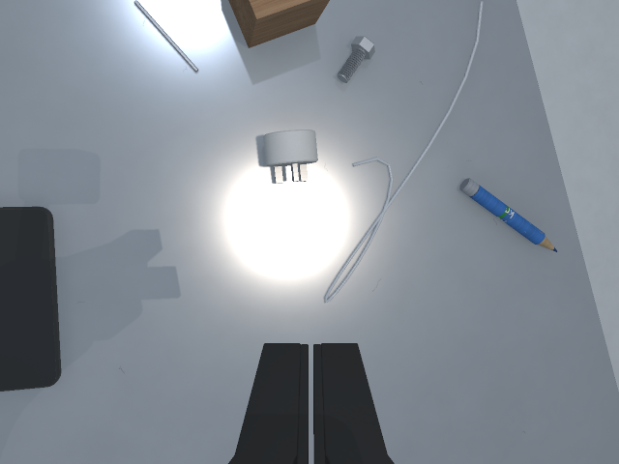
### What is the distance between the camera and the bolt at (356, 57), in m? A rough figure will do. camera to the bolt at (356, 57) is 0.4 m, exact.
0.4 m

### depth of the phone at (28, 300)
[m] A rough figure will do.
0.36 m

